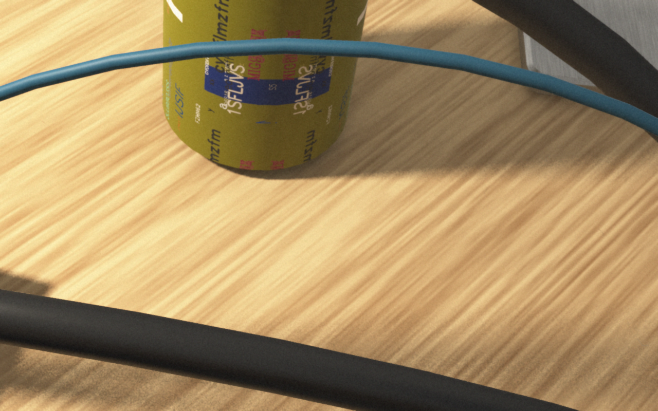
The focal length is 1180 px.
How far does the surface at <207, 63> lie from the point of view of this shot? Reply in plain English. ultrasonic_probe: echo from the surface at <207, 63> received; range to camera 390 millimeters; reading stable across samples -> That's 390 millimeters.
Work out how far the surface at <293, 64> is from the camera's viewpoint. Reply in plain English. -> It's 386 millimeters away.
